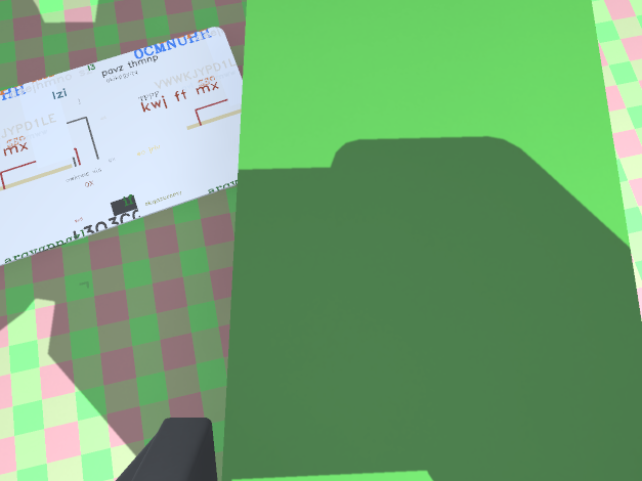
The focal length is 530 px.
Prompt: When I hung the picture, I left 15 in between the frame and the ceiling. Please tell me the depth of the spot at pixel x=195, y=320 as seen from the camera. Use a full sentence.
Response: The camera is separated from the spot at pixel x=195, y=320 by 5.9 in.

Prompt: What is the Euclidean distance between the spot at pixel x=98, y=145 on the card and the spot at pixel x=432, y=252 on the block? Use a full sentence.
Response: The vector from the spot at pixel x=98, y=145 on the card to the spot at pixel x=432, y=252 on the block has a length of 4.7 in.

